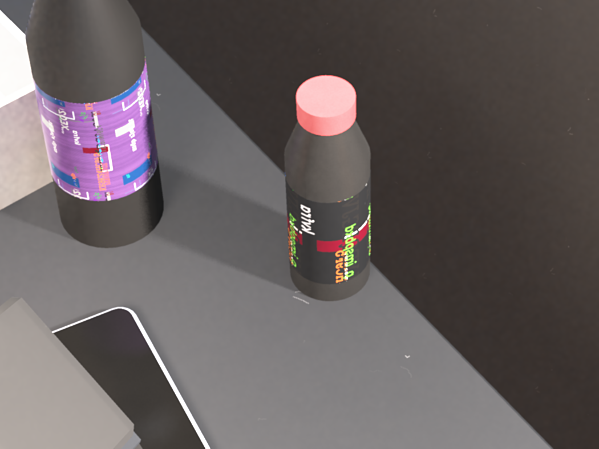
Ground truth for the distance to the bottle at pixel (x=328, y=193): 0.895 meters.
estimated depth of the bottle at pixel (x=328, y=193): 0.895 meters
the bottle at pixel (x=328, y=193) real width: 0.044 meters
